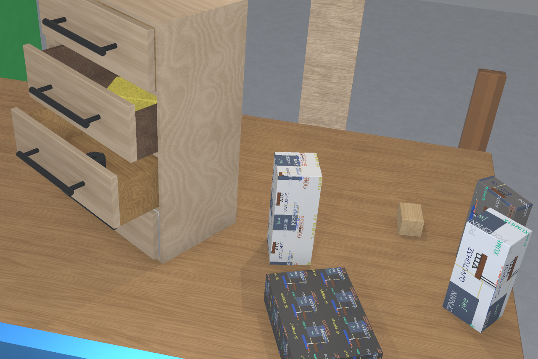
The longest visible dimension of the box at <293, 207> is 204 millimetres.
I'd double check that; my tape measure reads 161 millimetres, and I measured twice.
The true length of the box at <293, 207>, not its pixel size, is 161 millimetres.
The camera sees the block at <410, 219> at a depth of 1033 millimetres.
